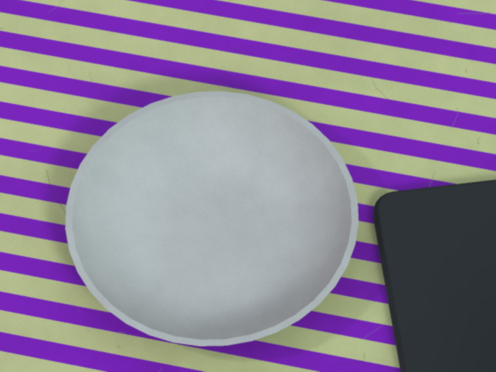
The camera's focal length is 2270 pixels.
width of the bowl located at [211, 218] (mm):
126
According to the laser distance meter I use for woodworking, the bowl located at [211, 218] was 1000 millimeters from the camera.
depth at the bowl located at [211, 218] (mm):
1000
